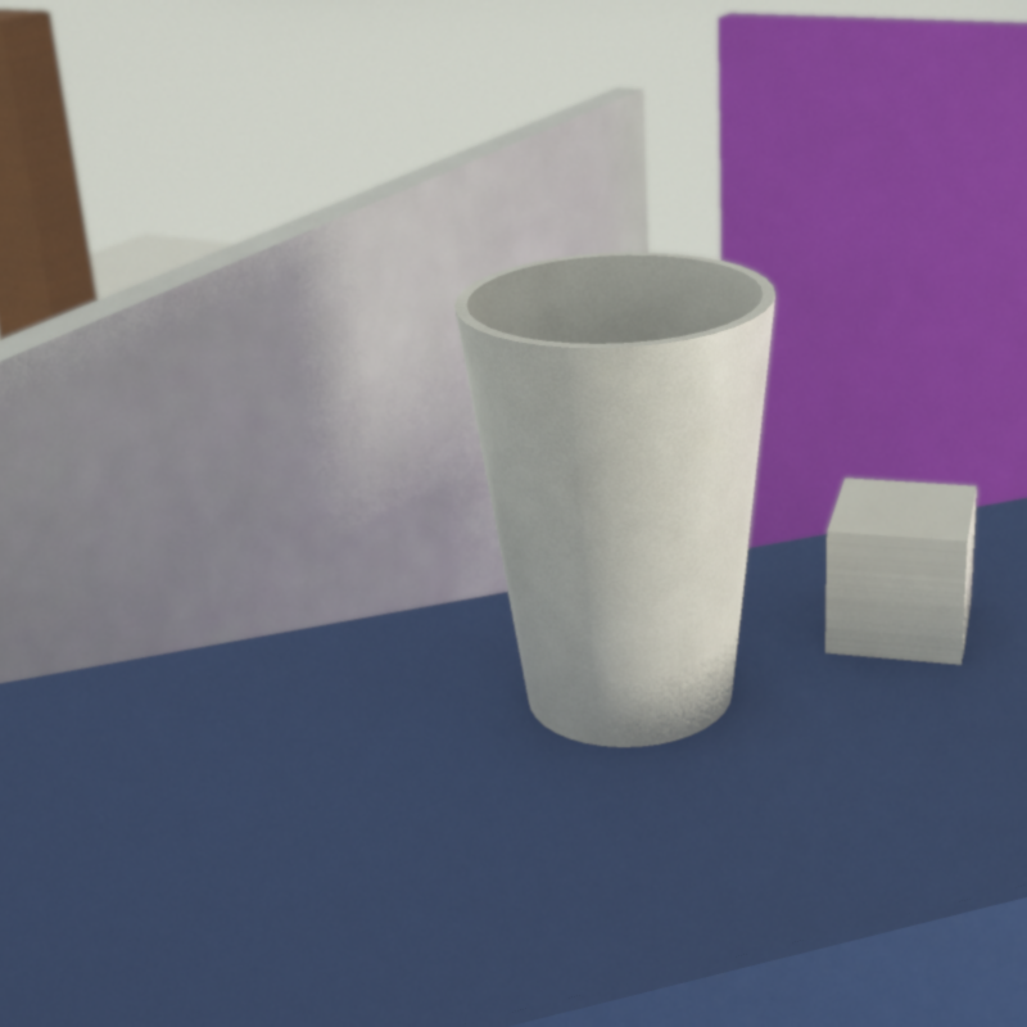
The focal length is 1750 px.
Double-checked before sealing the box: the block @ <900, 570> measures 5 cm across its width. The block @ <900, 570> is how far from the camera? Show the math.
True size ≈ 5.0 cm (as stated)
Opposite edges: (827, 566), (971, 575)
Size in the image = sqrt((971 - 827)^2 + (575 - 566)^2) = 144 px
Depth = focal length * true size / size in the image = 1750 * 5.0 / 144 = 60.8 cm
